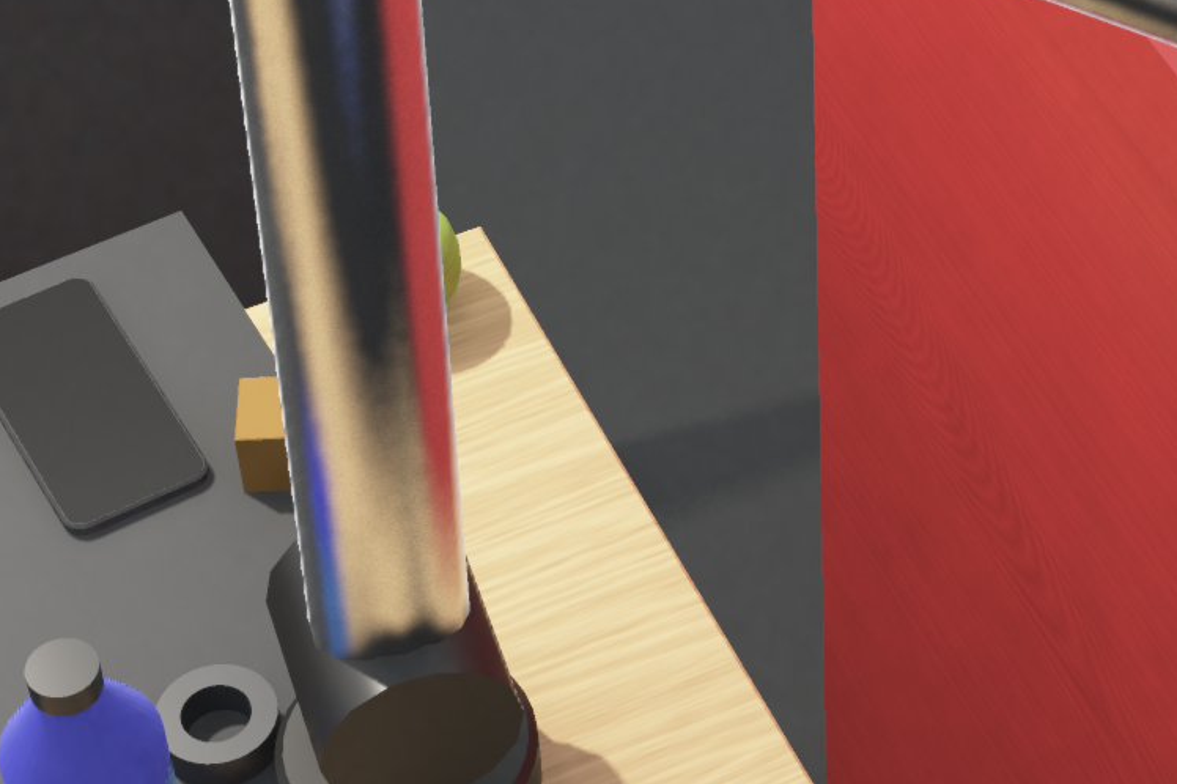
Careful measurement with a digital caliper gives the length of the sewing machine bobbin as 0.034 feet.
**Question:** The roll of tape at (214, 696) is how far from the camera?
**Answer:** 5.8 feet

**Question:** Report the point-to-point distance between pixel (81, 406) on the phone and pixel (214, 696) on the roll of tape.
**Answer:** 0.6 feet

